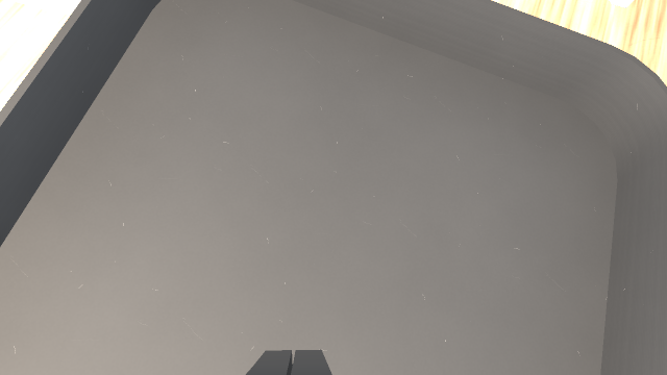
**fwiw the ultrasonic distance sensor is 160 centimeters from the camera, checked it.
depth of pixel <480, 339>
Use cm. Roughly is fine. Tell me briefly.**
Maybe 16 centimeters.

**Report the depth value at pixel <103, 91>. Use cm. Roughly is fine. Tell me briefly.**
About 17 centimeters.

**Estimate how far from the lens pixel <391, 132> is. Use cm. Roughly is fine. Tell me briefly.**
18 centimeters or so.

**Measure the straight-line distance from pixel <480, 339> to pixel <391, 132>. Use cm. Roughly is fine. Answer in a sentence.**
It comes to 8 centimeters.

